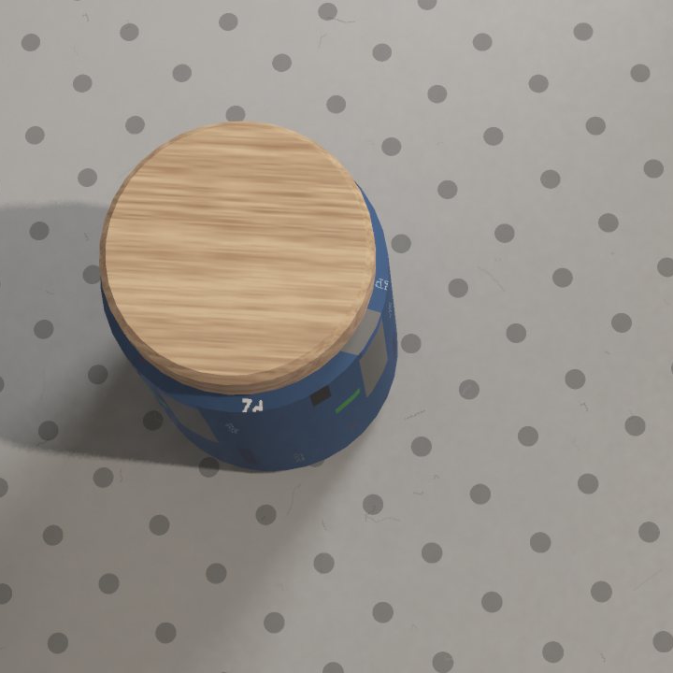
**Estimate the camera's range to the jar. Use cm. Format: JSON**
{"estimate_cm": 45.9}

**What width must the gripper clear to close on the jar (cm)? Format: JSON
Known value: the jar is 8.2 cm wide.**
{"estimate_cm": 8.2}

